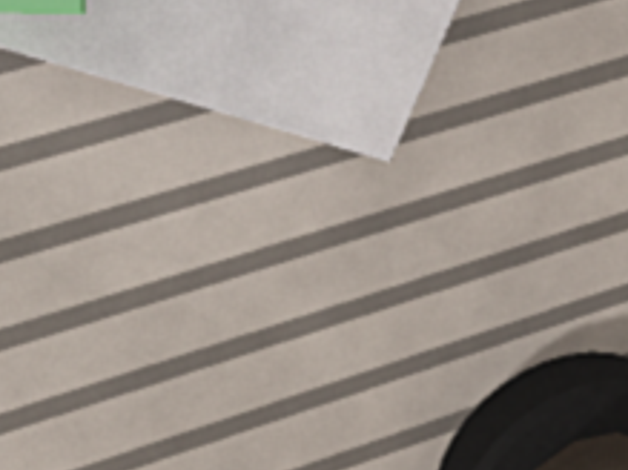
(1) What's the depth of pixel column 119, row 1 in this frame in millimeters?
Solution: 306
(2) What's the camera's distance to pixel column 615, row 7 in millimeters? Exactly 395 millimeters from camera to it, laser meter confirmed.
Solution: 395
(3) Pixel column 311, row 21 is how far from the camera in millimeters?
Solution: 328
